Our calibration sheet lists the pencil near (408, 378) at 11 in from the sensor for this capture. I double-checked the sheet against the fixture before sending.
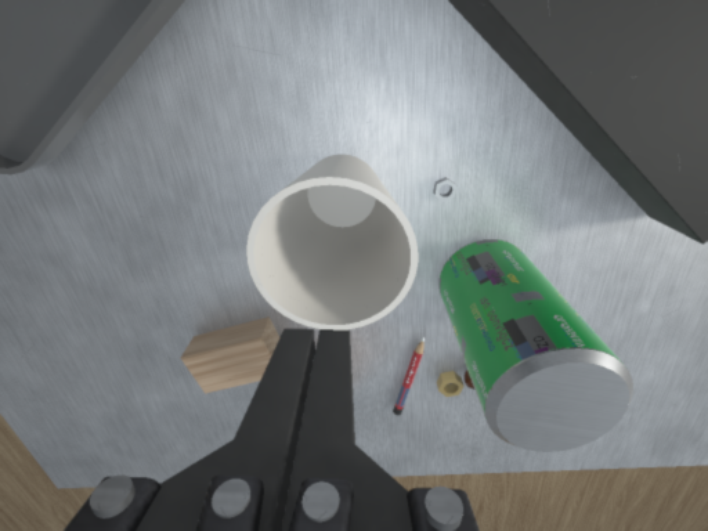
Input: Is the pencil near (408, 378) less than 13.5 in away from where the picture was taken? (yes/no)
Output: Yes.
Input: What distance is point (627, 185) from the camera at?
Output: Seen from the camera, point (627, 185) lies at a depth of 8 in.
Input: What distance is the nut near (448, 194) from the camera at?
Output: Seen from the camera, the nut near (448, 194) lies at a depth of 8.5 in.
